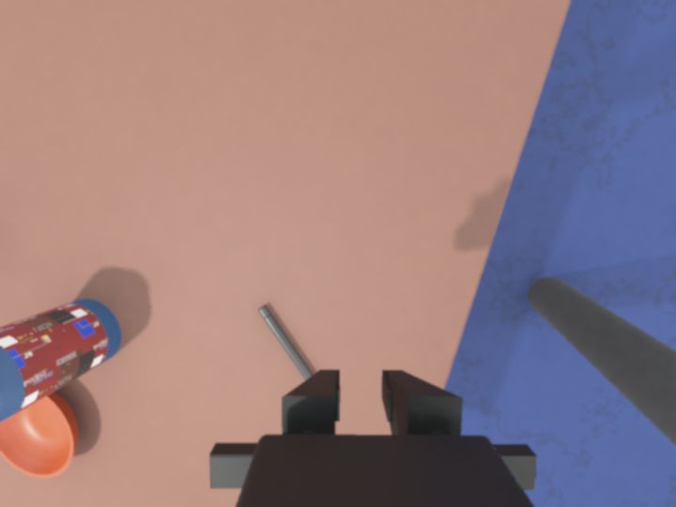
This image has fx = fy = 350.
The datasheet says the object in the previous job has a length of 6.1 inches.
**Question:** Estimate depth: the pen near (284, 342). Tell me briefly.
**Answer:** Measured from the camera, the pen near (284, 342) is 10.8 inches away.

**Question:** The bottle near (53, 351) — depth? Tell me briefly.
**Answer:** The bottle near (53, 351) is at a depth of 10 inches.

